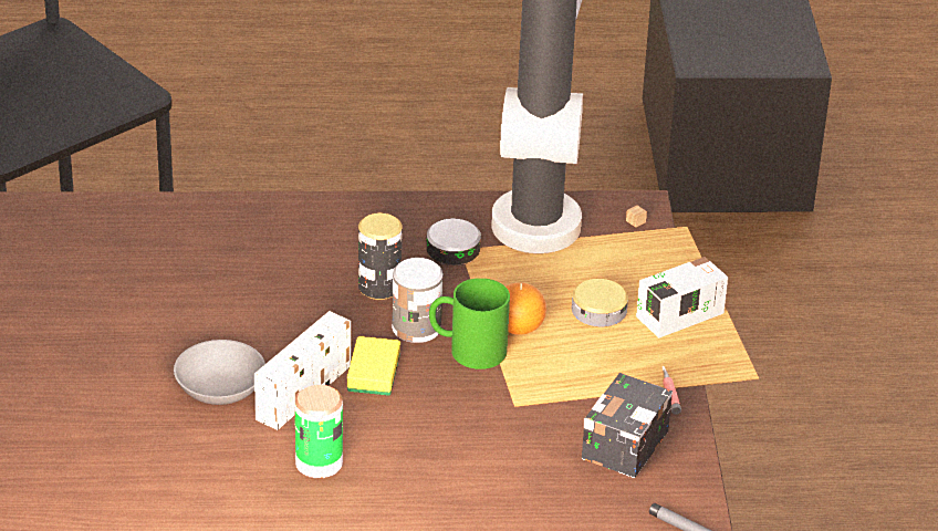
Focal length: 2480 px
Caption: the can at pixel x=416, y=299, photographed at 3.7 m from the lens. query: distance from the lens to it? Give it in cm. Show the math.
Depth = 370.0 cm, as given
Answer: 370.0 cm
